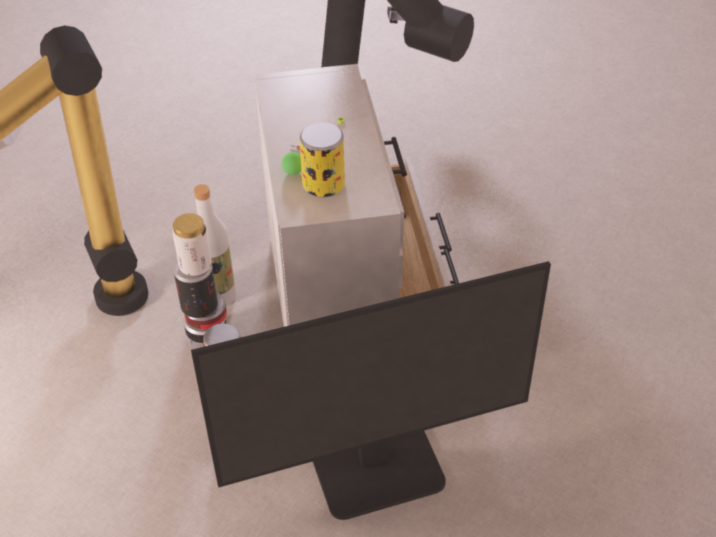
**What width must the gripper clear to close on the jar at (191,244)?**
about 0.06 m

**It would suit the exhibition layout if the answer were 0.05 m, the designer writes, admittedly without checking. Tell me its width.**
about 0.06 m

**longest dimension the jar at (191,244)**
about 0.12 m

